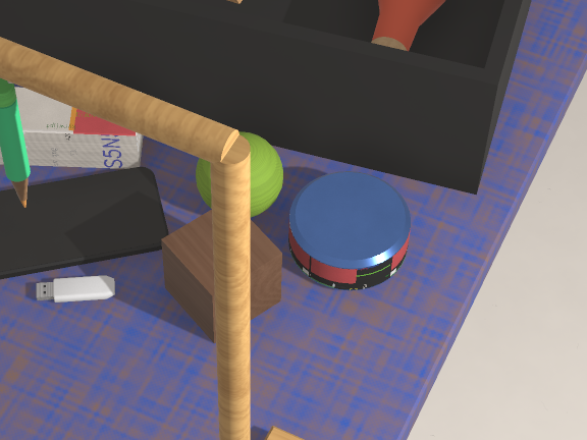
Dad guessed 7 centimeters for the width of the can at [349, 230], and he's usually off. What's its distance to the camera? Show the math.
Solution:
True size ≈ 8.4 cm
Edge pixels: (288, 230), (410, 230)
Size in pixels = 410 - 288 = 122 px
Focal length ≈ 1520 px
Depth = focal length · true size / size in pixels = 1520 · 8.4 / 122 = 104.7 cm
